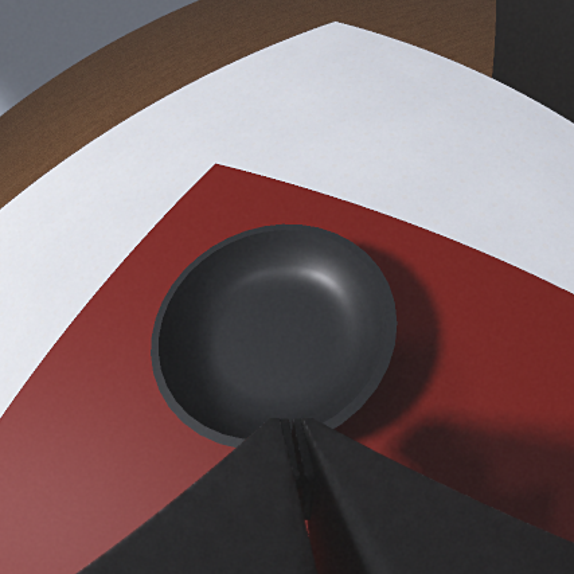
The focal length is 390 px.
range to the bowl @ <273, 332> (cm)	13.6
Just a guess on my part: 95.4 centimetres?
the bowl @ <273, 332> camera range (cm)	13.6
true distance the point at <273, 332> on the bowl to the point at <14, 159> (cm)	286.7
